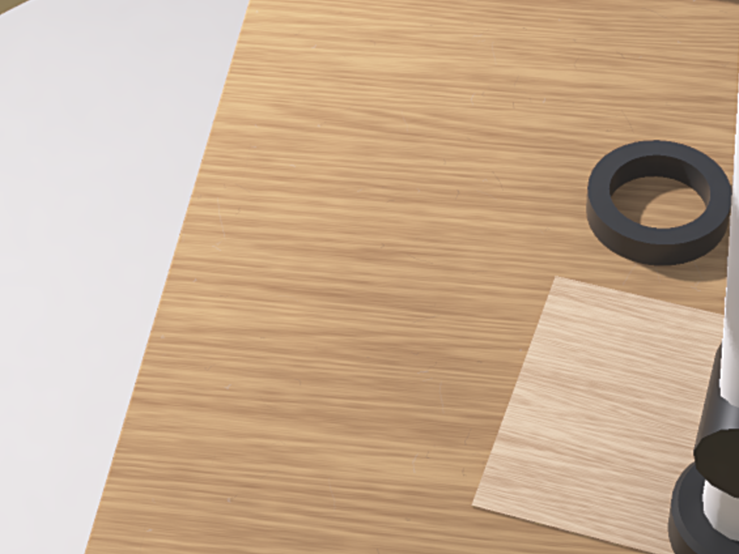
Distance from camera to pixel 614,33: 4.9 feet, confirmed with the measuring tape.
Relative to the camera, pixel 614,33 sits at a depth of 4.9 feet.
